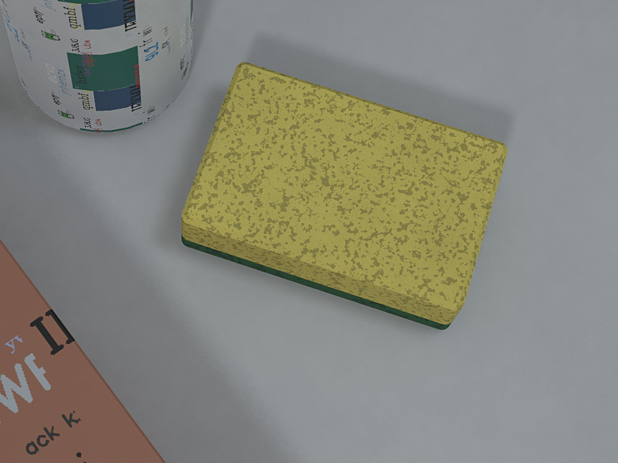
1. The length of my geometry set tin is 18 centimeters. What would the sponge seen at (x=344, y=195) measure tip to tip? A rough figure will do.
Roughly 10 centimeters
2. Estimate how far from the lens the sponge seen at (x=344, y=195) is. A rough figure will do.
Roughly 45 centimeters
